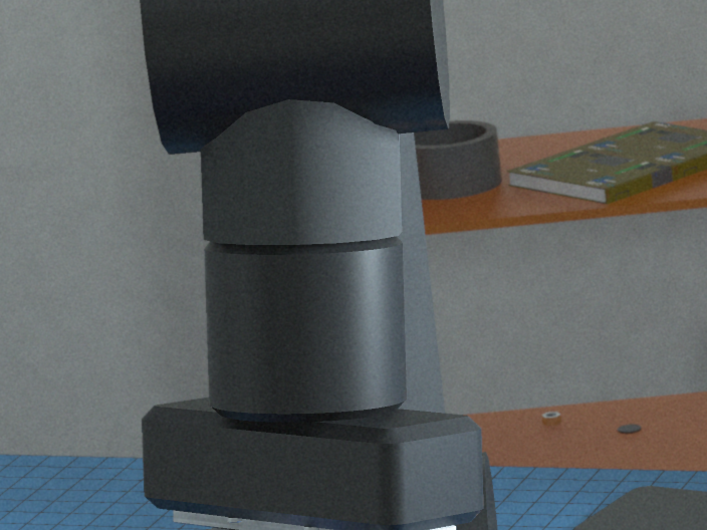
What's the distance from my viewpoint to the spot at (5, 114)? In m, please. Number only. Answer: 5.04
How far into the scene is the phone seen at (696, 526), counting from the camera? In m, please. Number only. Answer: 2.29
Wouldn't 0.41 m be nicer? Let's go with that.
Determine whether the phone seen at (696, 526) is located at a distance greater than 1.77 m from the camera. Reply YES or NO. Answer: YES
